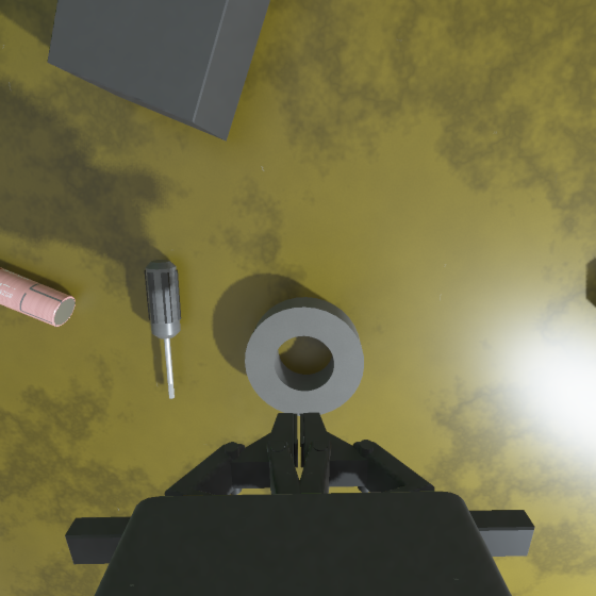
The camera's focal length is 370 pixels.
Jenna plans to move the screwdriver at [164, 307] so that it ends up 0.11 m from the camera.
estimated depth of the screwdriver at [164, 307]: 0.2 m.
